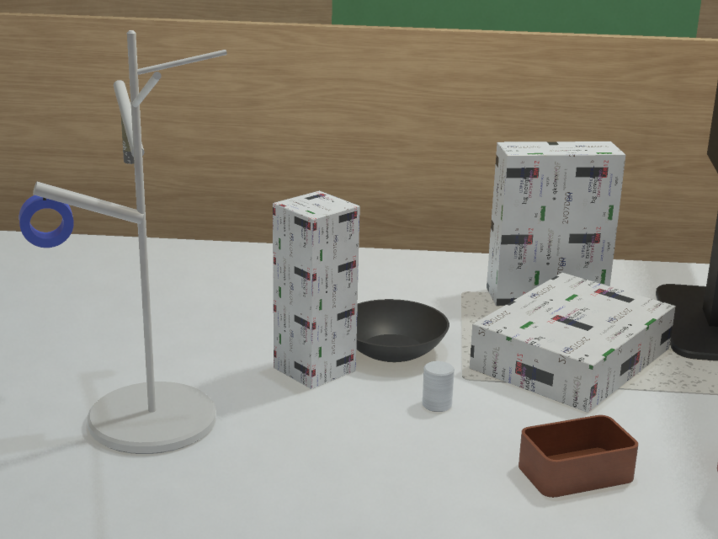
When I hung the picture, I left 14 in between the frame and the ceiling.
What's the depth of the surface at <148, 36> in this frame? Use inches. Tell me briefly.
Estimated at 69 in.
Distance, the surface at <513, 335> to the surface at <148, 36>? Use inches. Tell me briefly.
32 in or so.
